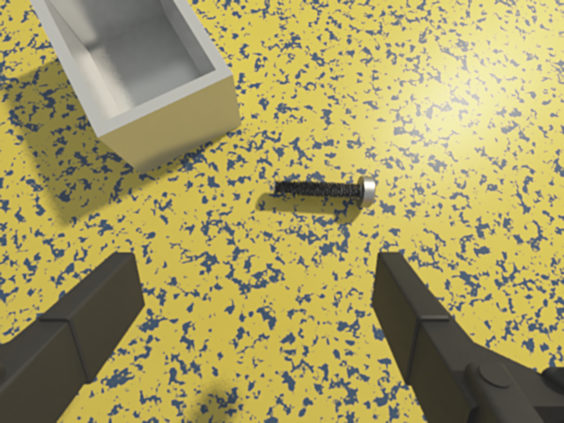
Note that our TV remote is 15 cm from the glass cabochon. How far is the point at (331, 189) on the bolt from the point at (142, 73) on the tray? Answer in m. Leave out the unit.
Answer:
0.148
